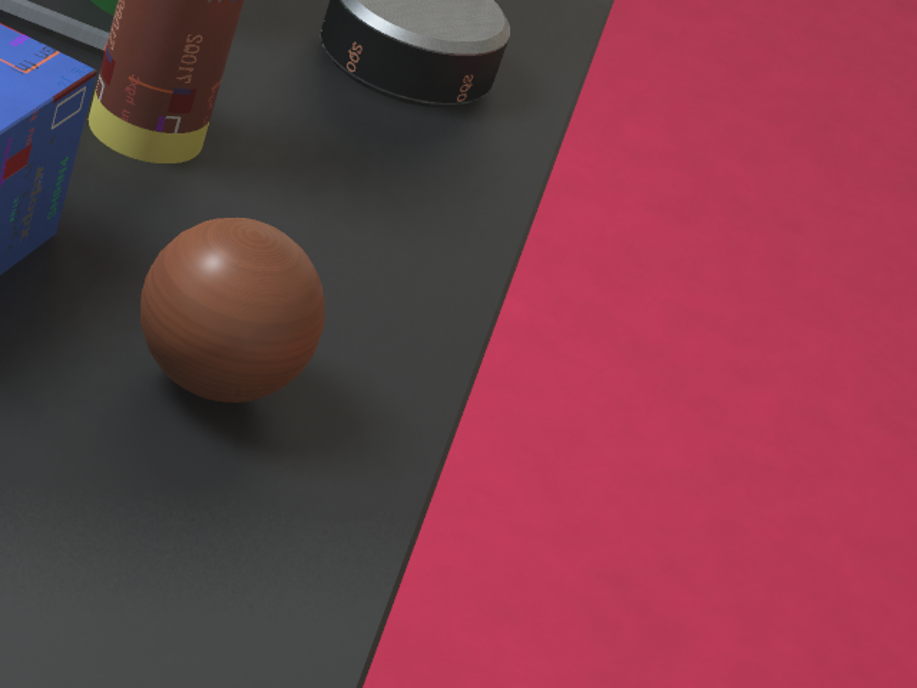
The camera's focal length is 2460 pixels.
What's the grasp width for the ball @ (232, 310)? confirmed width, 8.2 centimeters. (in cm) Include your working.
Physical span ≈ 8.2 cm (given)
No estimate is needed, so the answer is 8.2 cm.
